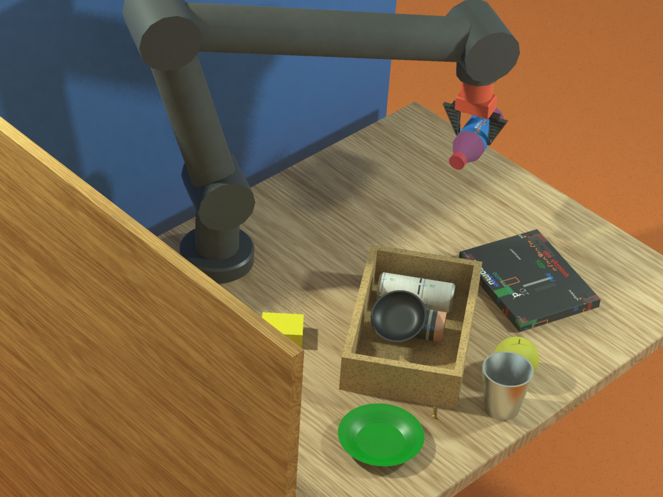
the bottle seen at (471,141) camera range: 3.11m
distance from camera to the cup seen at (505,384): 2.88m
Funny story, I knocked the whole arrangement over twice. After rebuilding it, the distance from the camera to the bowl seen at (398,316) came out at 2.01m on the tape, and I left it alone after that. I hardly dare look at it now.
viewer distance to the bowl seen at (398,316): 2.01m
